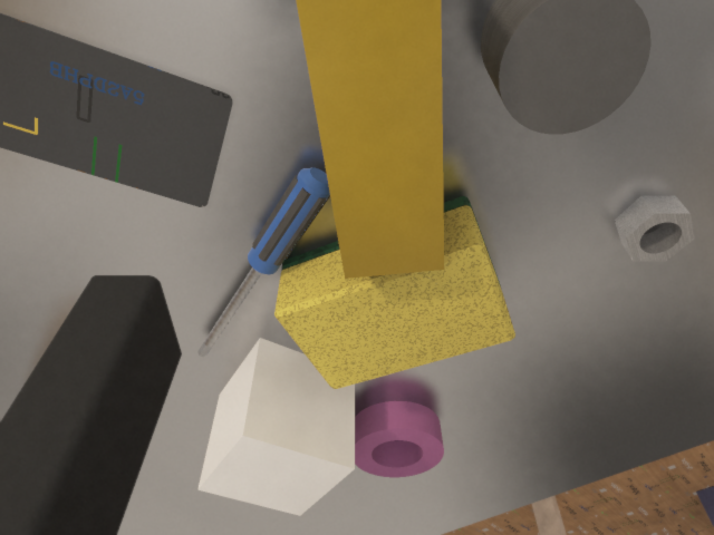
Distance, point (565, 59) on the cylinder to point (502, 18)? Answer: 2.4 centimeters
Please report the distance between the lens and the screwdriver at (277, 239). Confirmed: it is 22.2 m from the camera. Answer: It looks closer to 22.2 centimeters, so I'd double-check that 22.2 m.
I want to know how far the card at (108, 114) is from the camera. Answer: 20.2 centimeters
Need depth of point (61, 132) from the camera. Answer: 20.6 centimeters
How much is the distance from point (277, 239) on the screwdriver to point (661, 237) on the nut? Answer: 16.9 centimeters
